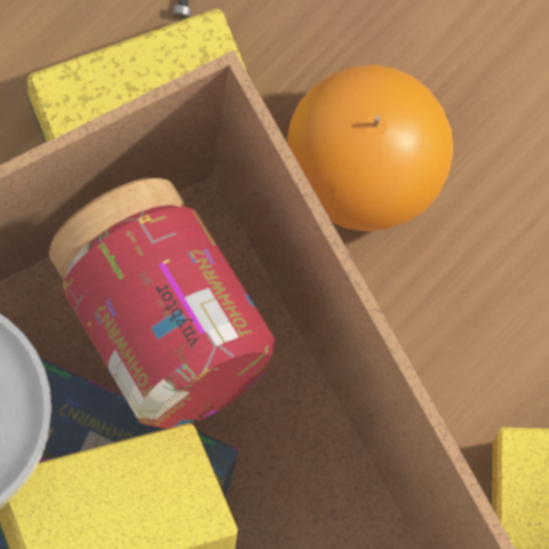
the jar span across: 0.07 m
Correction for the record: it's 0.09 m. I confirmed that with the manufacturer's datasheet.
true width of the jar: 0.09 m
